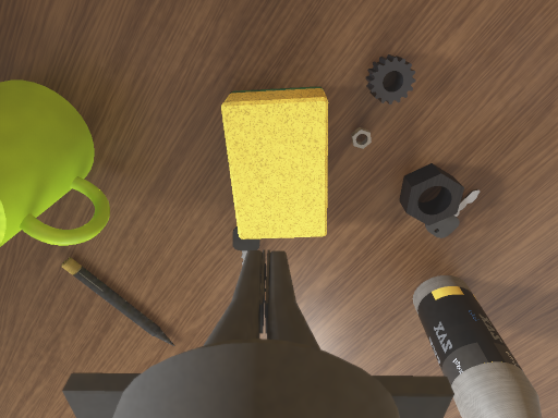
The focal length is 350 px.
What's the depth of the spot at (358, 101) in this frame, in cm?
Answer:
25 centimetres
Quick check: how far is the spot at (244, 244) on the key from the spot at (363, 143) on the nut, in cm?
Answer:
13.1 centimetres
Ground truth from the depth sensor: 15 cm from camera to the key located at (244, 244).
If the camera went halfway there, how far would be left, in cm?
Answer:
7.5 centimetres
